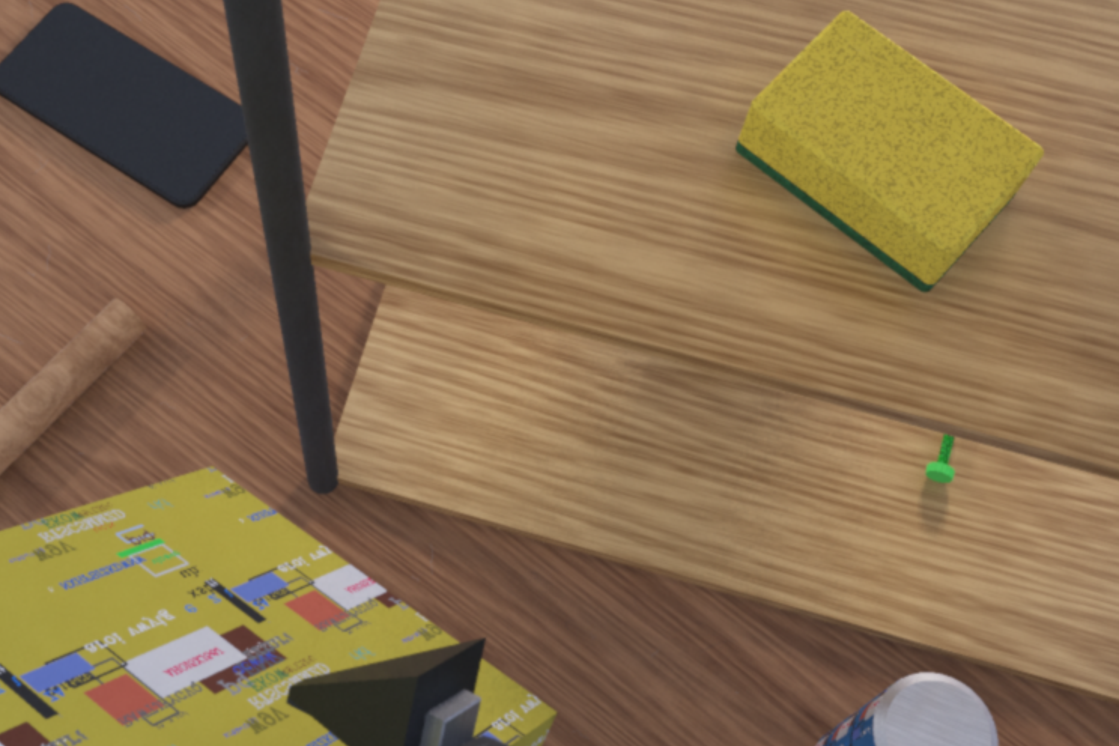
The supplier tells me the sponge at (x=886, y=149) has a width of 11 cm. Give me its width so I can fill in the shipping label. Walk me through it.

Physical size = 11.0 cm (from the question)
Answer: 11.0 cm
